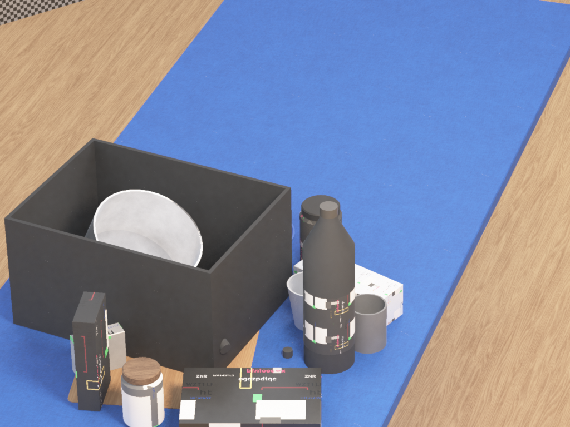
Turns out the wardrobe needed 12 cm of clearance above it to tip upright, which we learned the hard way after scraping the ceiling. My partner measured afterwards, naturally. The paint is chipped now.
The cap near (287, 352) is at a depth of 417 cm.
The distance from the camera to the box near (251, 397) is 398 cm.
